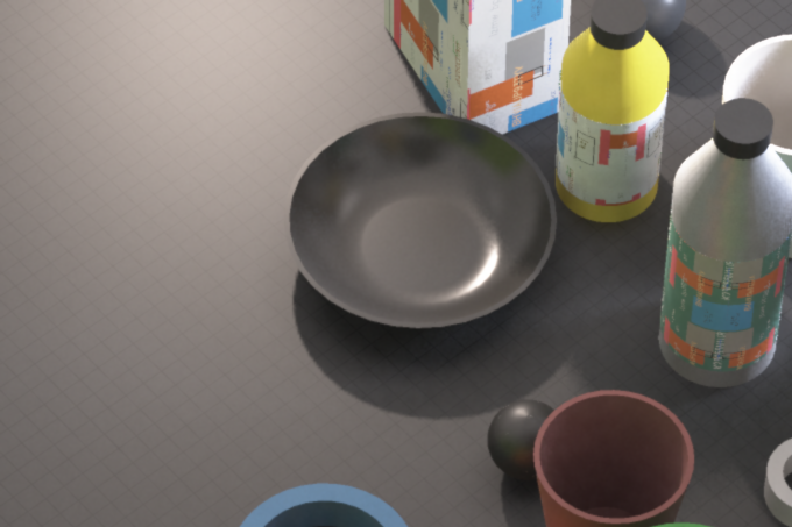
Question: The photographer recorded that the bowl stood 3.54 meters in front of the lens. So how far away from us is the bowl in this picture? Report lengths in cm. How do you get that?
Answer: Distance ≈ 354.0 cm (as stated)
There's nothing to calculate: the depth is 354.0 cm.
